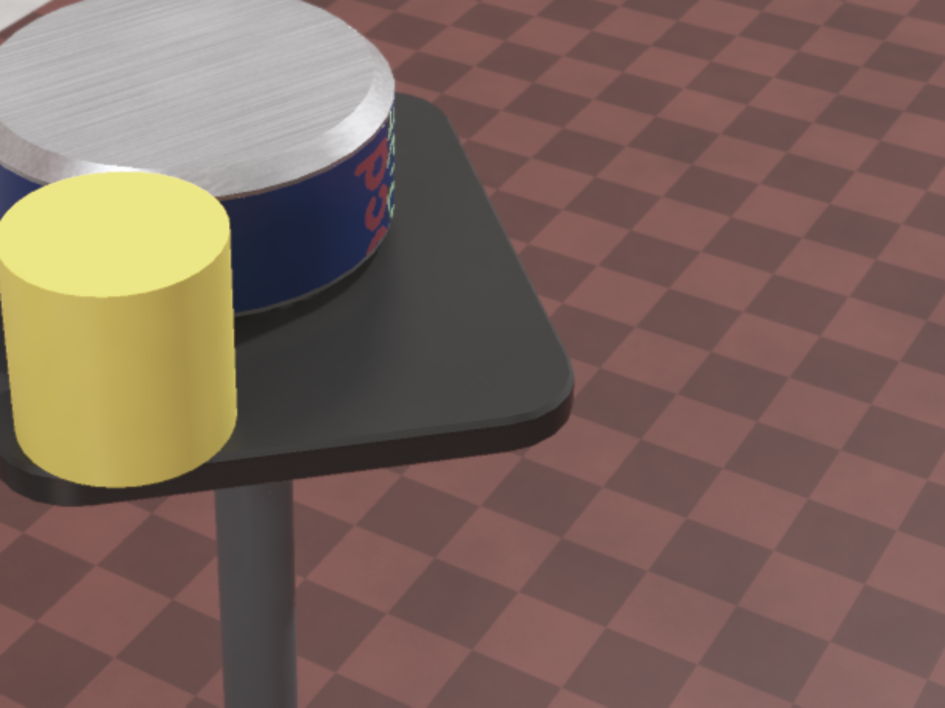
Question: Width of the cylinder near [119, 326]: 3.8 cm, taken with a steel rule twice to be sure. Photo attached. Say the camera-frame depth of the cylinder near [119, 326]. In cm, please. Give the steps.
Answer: Physical size = 3.8 cm, as given
Edge pixels: (5, 337), (232, 320)
Size in the image = √((232 − 5)² + (337 − 320)²) = 228 px
Focal length ≈ 2100 px
Distance from the camera = focal length × physical size / size in the image = 2100 × 3.8 / 228 = 35.0 cm
